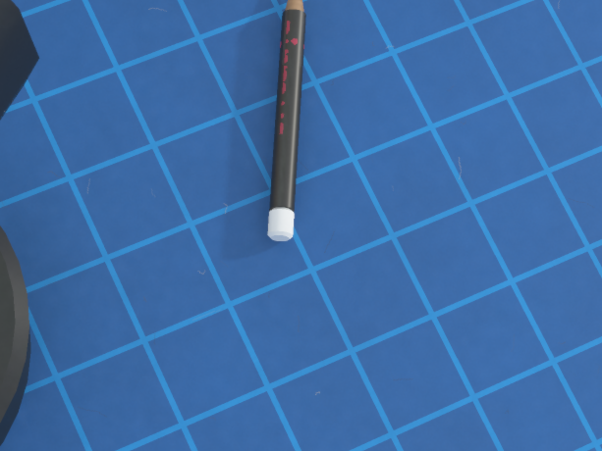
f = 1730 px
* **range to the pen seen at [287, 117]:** 56cm
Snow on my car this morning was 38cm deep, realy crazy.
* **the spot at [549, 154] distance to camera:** 57.7cm
